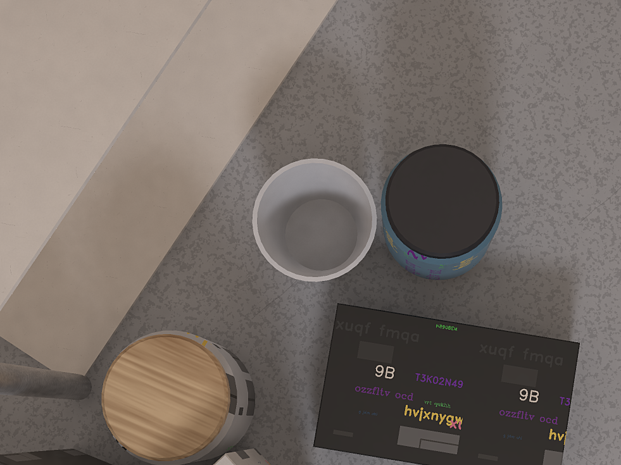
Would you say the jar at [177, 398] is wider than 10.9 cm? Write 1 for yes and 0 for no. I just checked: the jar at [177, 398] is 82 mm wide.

0

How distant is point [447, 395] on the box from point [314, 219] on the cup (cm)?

16.1

